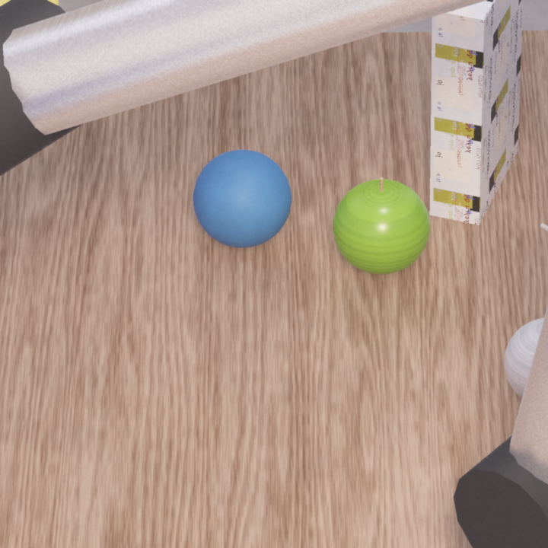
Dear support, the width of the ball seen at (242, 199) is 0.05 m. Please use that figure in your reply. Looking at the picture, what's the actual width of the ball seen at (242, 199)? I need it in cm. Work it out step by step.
Actual span = 5.0 cm (as stated)
No estimate is needed, so the answer is 5.0 cm.
